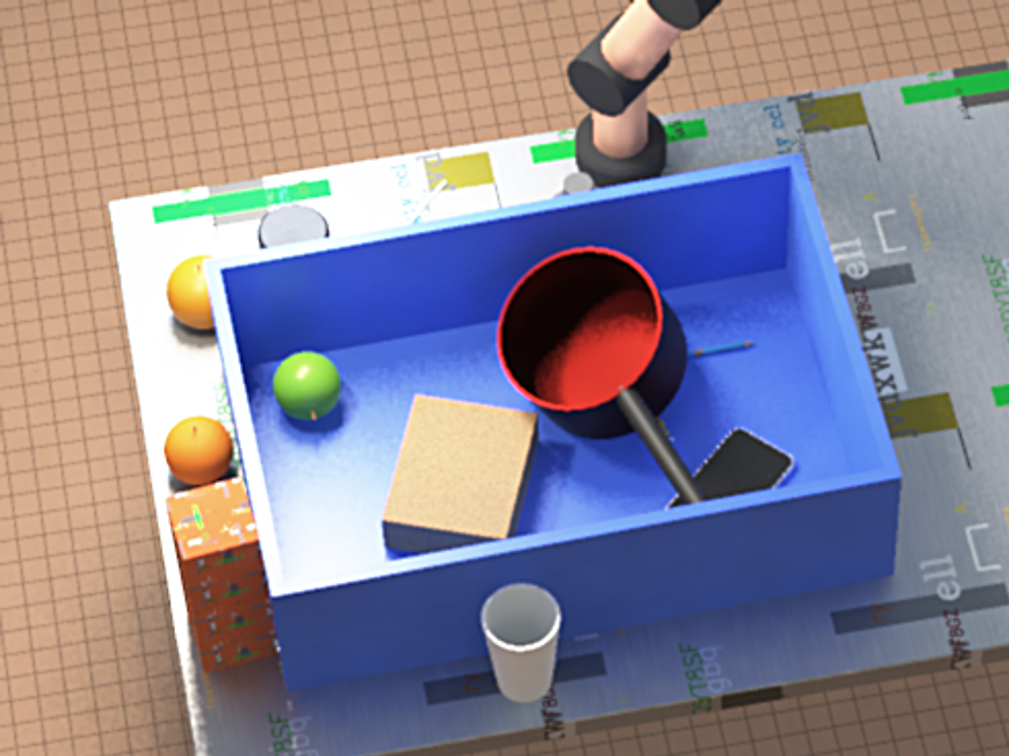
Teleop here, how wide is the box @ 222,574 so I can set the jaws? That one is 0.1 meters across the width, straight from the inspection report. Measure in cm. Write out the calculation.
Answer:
Physical size ≈ 10.0 cm, as given
Answer: 10.0 cm
